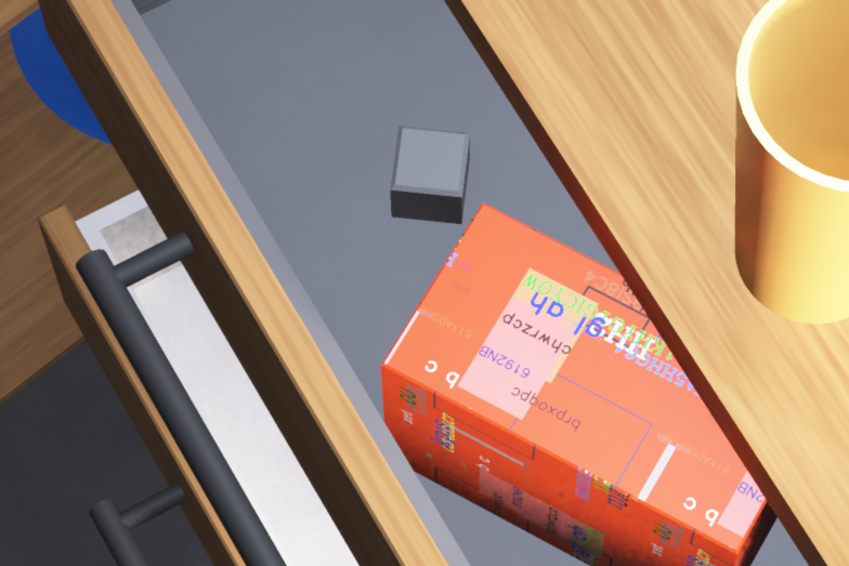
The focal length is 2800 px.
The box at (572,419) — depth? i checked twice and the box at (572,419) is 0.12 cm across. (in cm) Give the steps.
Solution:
0.12 cm can't be right, so I'll go by the picture.
Actual size ≈ 12.3 cm
Endpoints: (412, 316), (772, 510)
Size in the image = √((772 − 412)² + (510 − 316)²) = 409 px
Depth = focal length × actual size ÷ size in the image = 2800 × 12.3 ÷ 409 = 84.2 cm
